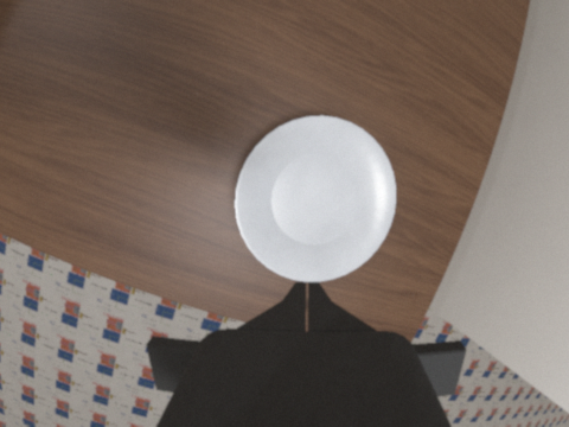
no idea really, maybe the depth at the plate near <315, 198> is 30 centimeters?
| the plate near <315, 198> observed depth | 35.4 centimeters |
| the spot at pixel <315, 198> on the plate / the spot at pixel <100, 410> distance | 166.9 centimeters |
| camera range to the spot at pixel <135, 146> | 31.1 centimeters |
